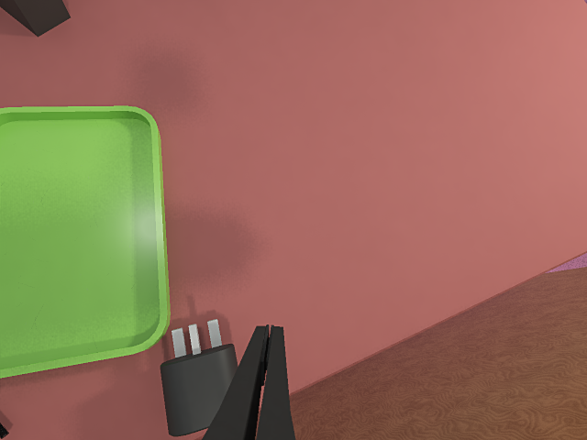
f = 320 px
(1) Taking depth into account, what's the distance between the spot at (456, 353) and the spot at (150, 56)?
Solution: Looks like 43.5 cm.
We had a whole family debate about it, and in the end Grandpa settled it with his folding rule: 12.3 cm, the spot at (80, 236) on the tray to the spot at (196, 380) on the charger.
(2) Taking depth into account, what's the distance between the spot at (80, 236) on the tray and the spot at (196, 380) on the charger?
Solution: The stated value is 12.3 cm.
